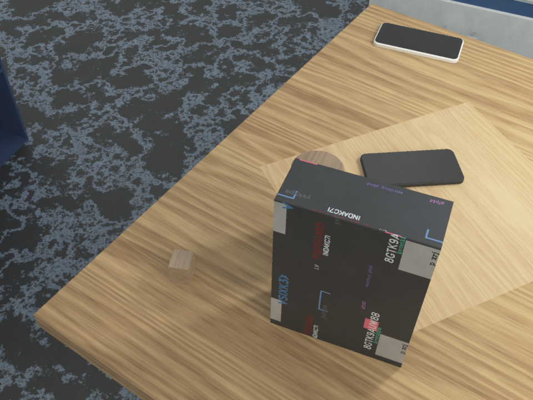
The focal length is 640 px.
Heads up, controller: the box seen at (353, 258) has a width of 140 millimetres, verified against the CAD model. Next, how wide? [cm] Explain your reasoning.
Real size ≈ 14.0 cm, as given
No estimate is needed, so the answer is 14.0 cm.
